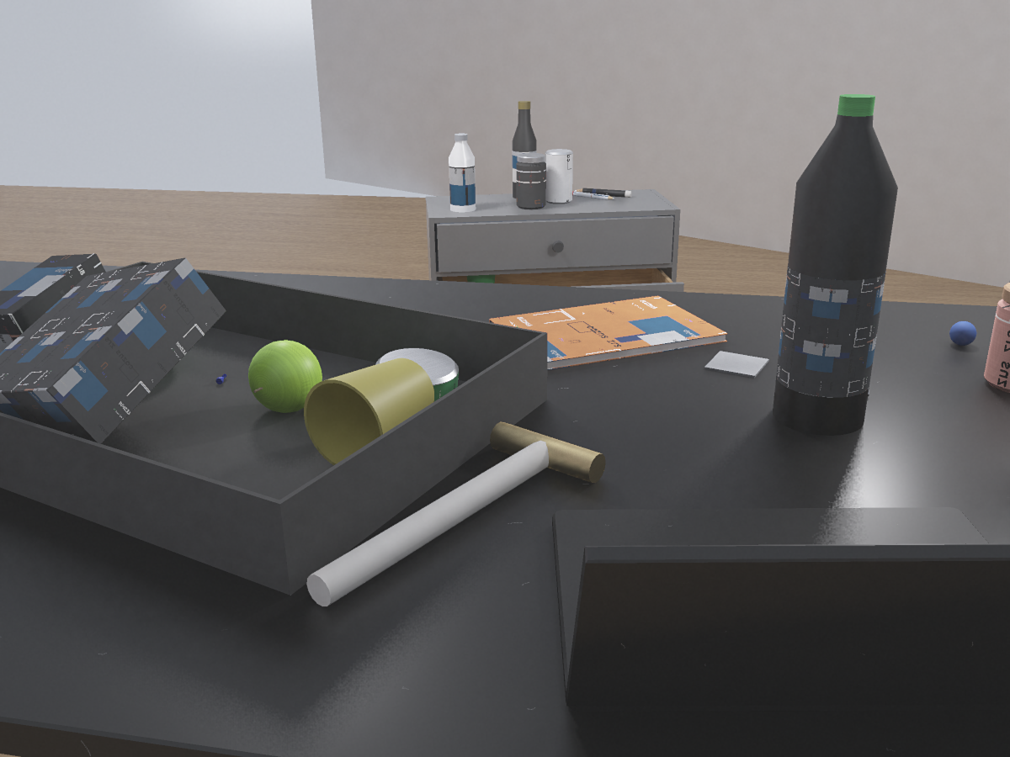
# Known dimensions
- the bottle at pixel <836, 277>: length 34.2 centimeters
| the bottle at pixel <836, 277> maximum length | 34.2 centimeters |
